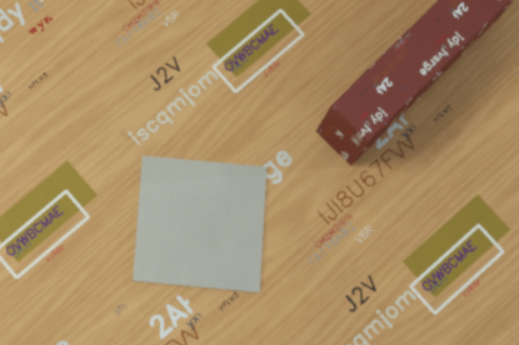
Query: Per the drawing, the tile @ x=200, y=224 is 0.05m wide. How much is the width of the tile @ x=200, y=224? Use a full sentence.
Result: The width of the tile @ x=200, y=224 is 0.05m.
